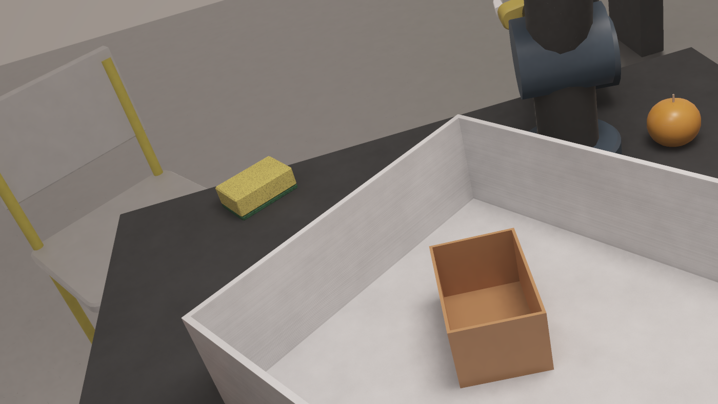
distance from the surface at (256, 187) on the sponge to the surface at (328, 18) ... 336.3cm
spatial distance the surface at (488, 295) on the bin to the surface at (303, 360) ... 20.5cm
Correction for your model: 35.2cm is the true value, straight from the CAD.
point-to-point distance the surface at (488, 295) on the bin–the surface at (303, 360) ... 35.2cm
